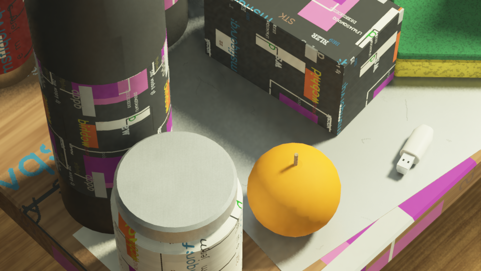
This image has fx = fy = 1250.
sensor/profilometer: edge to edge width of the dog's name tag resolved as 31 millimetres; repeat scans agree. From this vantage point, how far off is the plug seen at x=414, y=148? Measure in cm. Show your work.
Actual size ≈ 1.4 cm
Edge pixels: (405, 144), (423, 155)
Size in the image = √((423 - 405)² + (155 - 144)²) = 21 px
Distance from the camera = focal length · actual size / size in the image = 1250 · 1.4 / 21 = 83.3 cm
